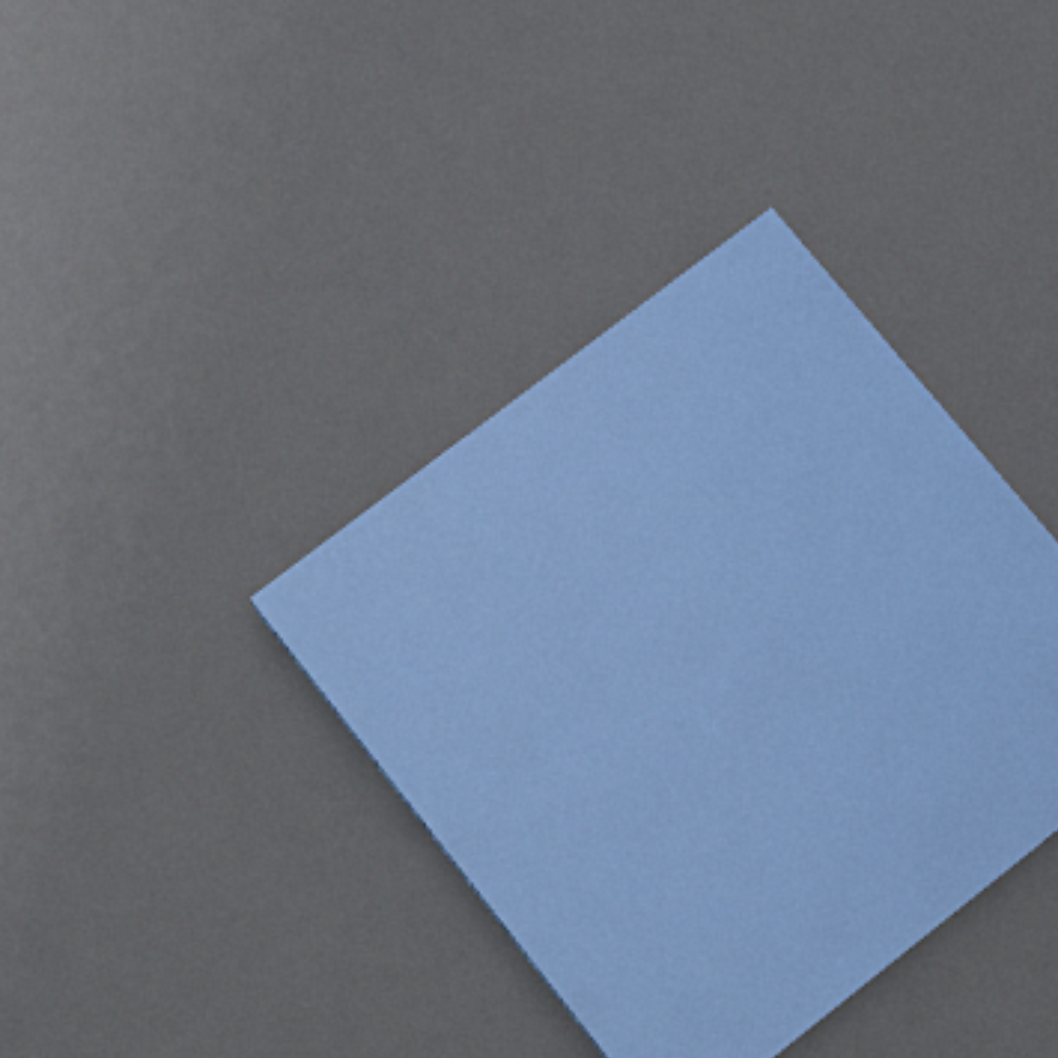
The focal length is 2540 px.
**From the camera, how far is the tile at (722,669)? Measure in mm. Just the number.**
202

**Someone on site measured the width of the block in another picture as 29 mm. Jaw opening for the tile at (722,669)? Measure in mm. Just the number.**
54

